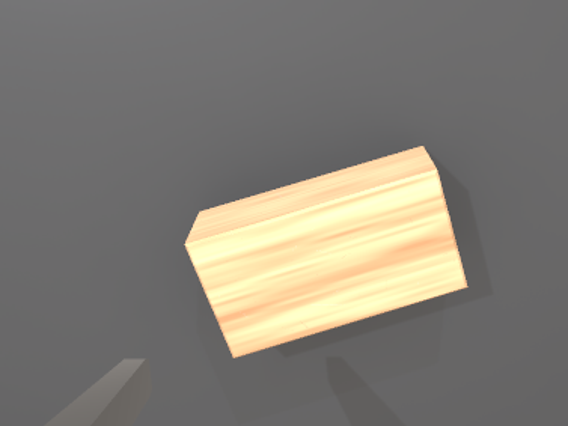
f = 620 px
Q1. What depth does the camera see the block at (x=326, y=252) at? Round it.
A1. 16 cm

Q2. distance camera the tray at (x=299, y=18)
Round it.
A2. 16 cm

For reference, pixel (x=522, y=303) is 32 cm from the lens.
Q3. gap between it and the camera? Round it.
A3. 32 cm

